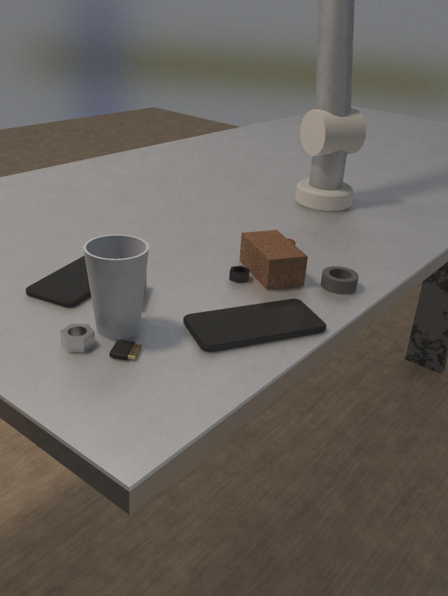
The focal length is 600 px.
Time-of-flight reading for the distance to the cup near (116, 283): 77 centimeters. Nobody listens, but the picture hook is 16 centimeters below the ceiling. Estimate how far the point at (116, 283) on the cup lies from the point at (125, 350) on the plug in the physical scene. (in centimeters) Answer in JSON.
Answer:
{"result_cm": 9}
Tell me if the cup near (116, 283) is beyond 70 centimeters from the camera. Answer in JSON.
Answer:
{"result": true}
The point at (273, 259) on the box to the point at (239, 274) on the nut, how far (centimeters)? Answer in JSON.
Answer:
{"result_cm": 7}
